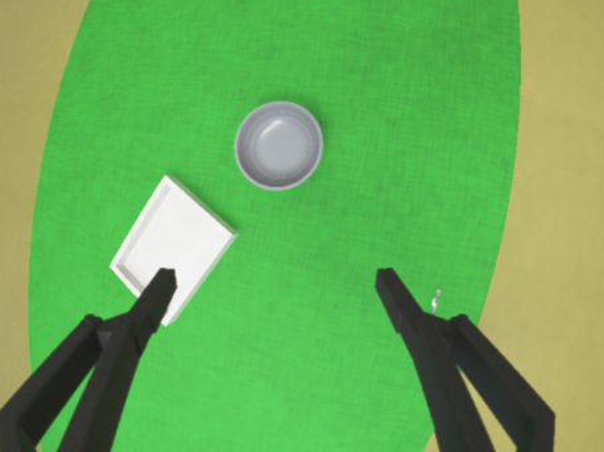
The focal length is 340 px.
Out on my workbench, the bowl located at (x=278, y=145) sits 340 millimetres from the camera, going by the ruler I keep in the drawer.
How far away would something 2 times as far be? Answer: 680 millimetres
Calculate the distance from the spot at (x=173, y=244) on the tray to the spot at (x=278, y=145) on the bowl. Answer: 163 millimetres
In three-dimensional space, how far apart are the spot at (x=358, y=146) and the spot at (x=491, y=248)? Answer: 172 millimetres
